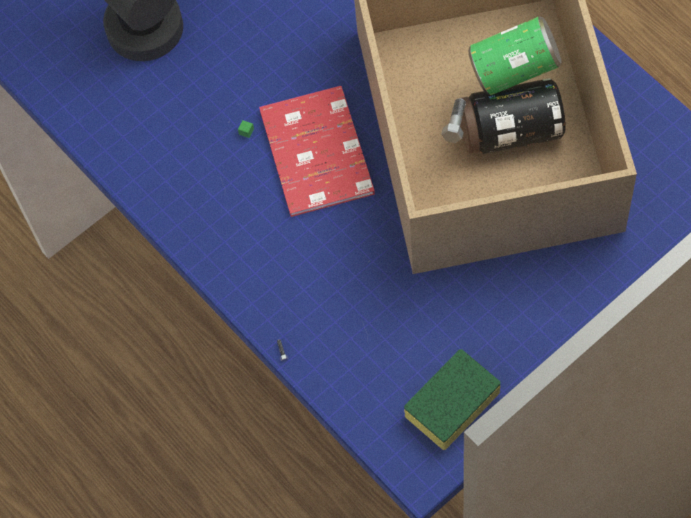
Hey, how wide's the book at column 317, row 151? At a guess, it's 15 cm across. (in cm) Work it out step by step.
Distance ~ 246.6 cm
Endpoints: (275, 163), (357, 138)
Size in the image = sqrt((357 - 275)**2 + (163 - 138)**2) = 86 px
Focal length ~ 1750 px
Actual size = distance * size in the image / focal length = 246.6 * 86 / 1750 = 12.1 cm
